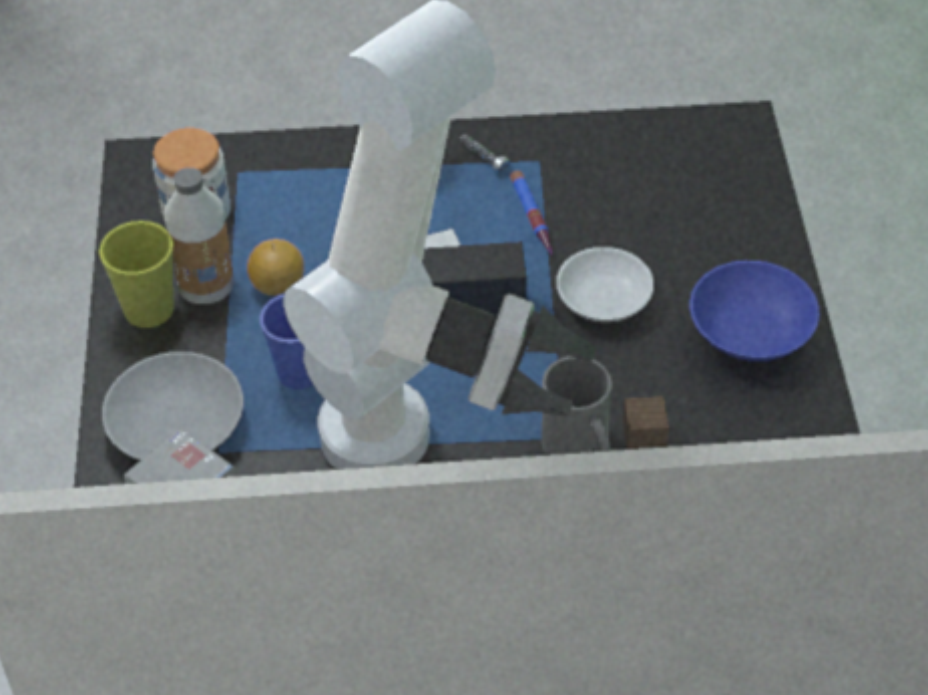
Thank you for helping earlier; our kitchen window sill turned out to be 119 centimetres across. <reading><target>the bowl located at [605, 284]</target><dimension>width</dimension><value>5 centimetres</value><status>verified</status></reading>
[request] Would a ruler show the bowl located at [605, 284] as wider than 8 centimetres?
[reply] No.
